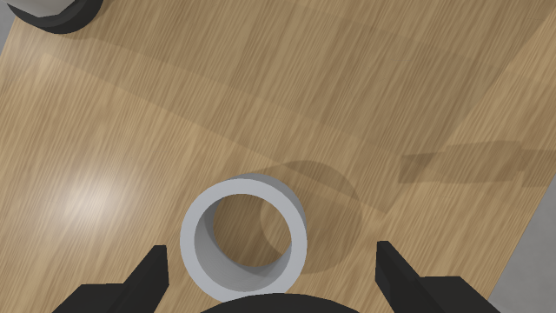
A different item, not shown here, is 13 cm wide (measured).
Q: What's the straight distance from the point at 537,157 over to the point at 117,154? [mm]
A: 375 millimetres
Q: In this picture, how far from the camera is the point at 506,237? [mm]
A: 256 millimetres
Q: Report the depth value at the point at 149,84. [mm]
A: 279 millimetres
